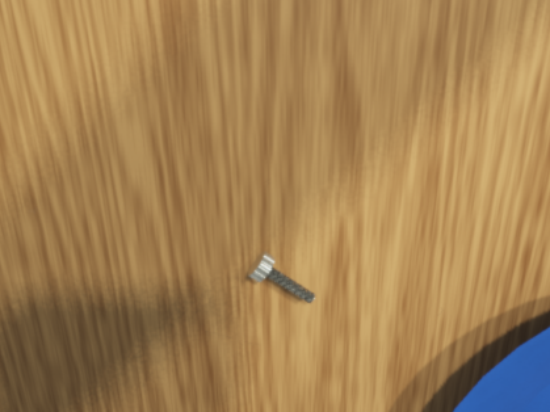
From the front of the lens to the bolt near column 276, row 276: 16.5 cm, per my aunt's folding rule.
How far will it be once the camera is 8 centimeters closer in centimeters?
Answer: 8.5 centimeters
